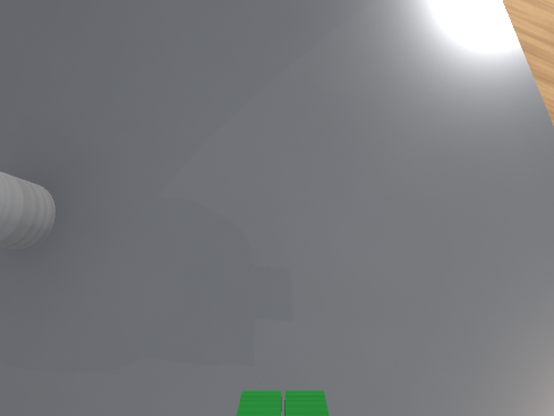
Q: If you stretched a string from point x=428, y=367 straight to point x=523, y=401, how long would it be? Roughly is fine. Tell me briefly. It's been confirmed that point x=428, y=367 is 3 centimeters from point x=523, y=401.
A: Going straight from point x=428, y=367 to point x=523, y=401 covers 3 centimeters.
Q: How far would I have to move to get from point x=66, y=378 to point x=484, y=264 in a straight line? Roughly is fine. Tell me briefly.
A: The vector from point x=66, y=378 to point x=484, y=264 has a length of 16 centimeters.
